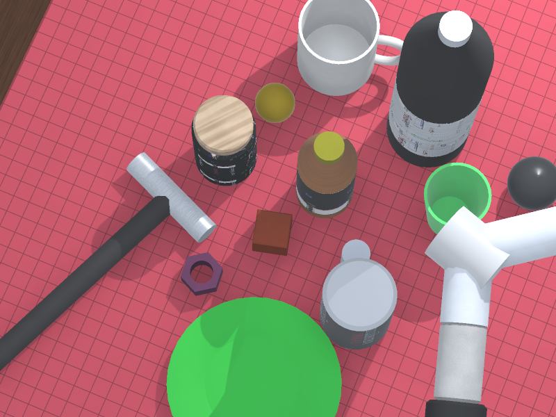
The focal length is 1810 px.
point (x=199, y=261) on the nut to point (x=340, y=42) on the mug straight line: 1 ft
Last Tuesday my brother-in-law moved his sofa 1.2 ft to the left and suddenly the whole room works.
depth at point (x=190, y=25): 6 ft
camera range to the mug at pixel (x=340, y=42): 6 ft
